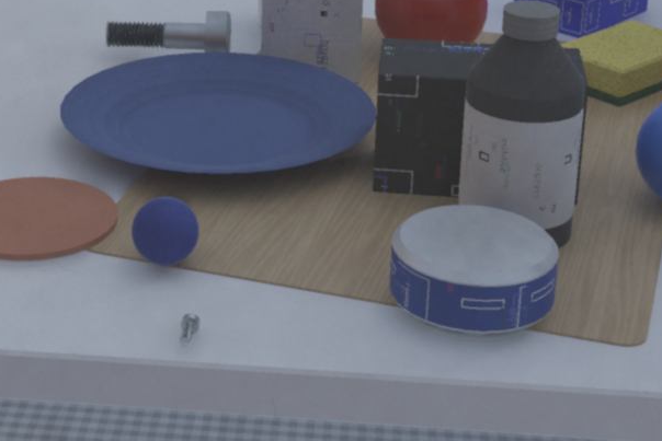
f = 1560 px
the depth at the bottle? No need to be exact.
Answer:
roughly 83 centimetres
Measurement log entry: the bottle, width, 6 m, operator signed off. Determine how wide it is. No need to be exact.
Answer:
That 6 m doesn't fit this picture. I'd estimate 6 centimetres.
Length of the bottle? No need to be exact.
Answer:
roughly 12 centimetres
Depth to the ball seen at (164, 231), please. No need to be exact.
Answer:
roughly 82 centimetres
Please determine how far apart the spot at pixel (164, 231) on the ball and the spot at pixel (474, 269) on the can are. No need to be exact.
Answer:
roughly 16 centimetres
